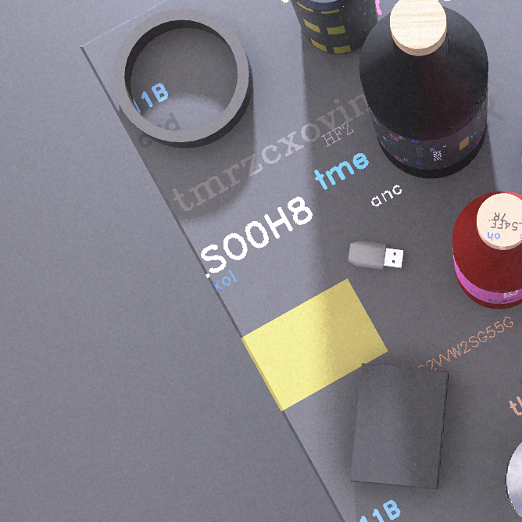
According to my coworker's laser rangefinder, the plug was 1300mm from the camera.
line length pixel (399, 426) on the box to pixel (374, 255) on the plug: 116mm
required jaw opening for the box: 56mm
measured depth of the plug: 1300mm
